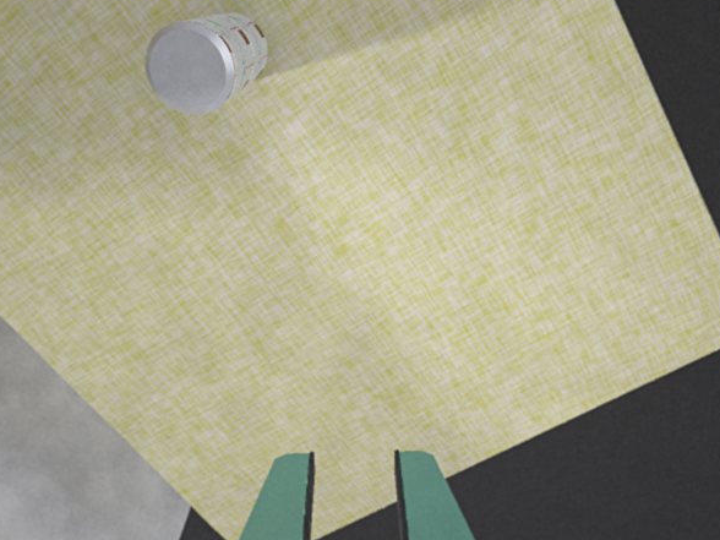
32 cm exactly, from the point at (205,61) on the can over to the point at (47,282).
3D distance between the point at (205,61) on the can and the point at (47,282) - 32 cm
